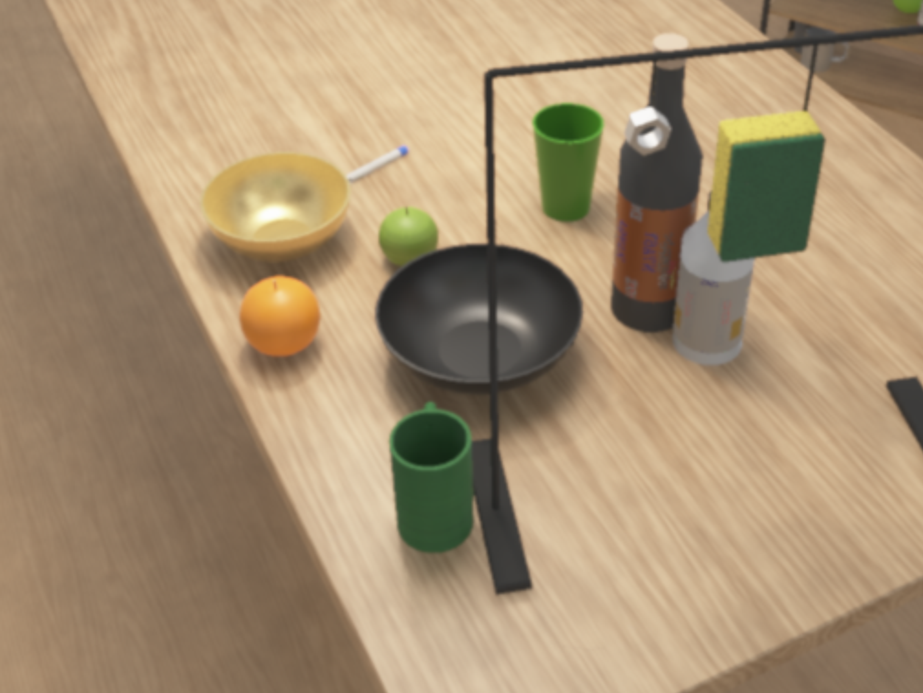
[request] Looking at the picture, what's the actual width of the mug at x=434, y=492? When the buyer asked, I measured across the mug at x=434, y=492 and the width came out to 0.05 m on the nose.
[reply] 0.05 m
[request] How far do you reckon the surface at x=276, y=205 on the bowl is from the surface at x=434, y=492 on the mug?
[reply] 0.404 m
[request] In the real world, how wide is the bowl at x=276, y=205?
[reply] 0.121 m
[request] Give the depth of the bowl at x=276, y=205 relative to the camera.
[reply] 1.151 m
